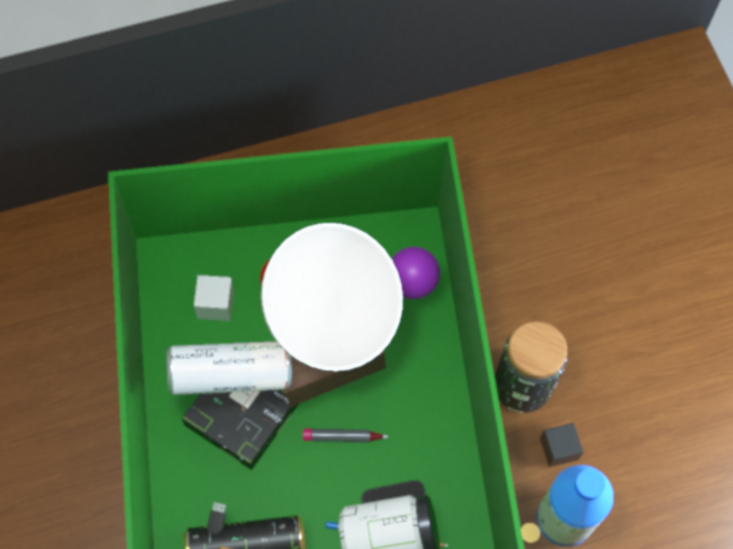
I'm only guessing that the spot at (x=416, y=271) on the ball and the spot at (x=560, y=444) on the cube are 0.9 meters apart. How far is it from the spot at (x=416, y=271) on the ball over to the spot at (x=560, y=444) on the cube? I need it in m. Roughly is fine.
Close to 0.3 meters.
